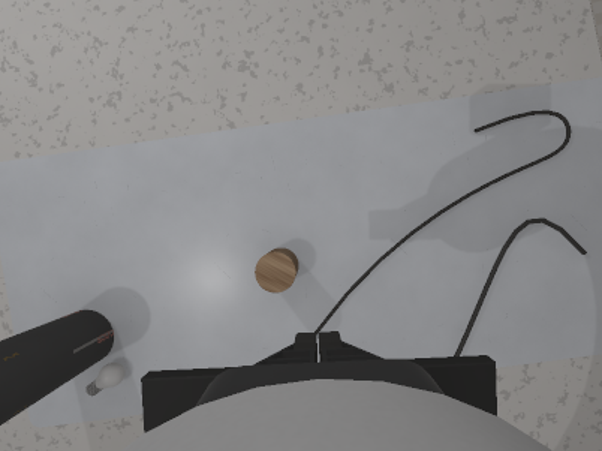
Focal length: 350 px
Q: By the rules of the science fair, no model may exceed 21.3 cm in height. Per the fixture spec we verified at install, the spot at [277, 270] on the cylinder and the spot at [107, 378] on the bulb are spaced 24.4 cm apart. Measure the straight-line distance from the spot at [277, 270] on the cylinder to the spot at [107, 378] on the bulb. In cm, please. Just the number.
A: 24.4
